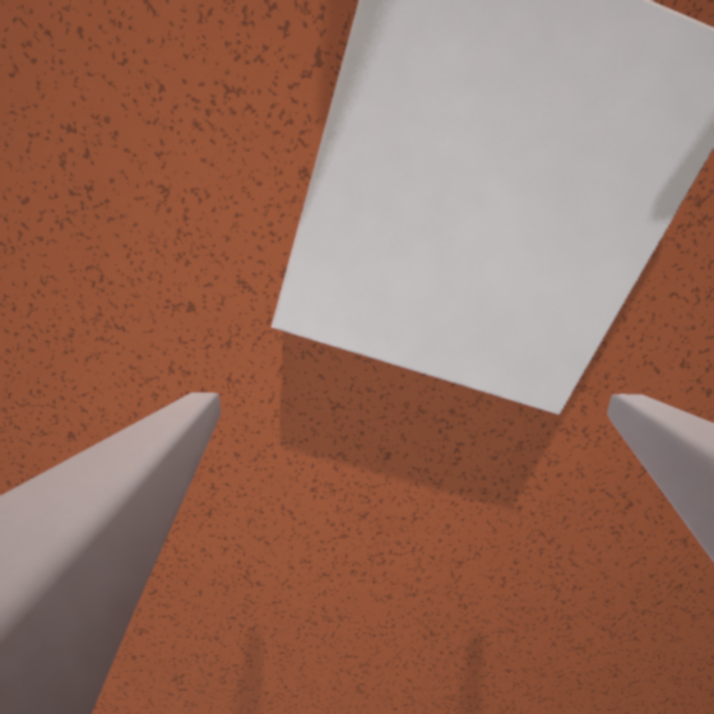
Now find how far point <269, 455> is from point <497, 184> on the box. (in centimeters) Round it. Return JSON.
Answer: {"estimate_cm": 12}
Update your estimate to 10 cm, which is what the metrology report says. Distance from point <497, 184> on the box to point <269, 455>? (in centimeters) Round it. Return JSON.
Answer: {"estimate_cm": 10}
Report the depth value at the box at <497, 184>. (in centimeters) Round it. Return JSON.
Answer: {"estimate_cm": 9}
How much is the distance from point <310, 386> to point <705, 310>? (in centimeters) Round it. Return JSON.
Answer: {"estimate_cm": 11}
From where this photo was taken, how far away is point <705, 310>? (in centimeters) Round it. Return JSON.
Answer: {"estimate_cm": 12}
